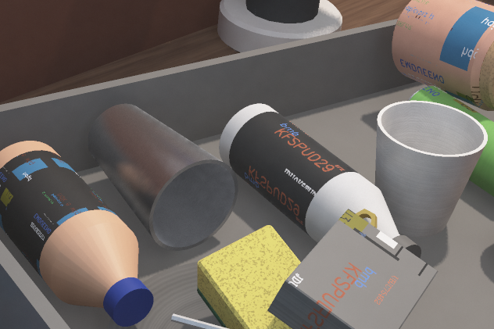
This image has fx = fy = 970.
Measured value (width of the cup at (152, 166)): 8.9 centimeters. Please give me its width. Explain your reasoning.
Real size = 8.9 cm (your figure)
There's nothing to calculate: the width is 8.9 cm.
